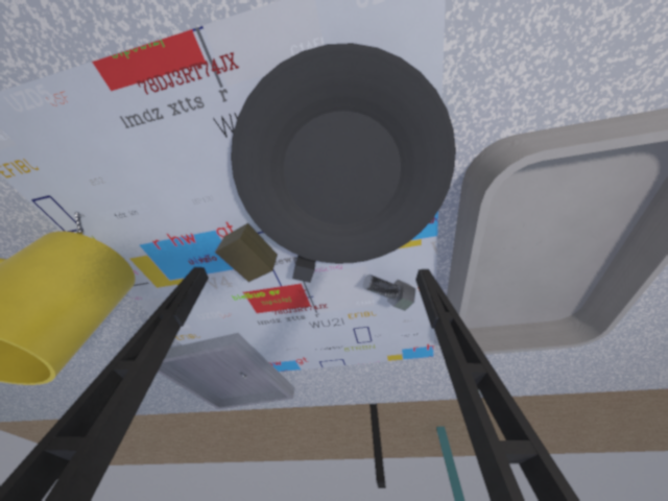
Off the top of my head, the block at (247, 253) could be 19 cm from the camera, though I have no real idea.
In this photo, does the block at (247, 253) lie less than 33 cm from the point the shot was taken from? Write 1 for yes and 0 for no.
1
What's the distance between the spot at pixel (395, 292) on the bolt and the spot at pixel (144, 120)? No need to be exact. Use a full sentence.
The Euclidean distance from the spot at pixel (395, 292) on the bolt to the spot at pixel (144, 120) measures 24 cm.
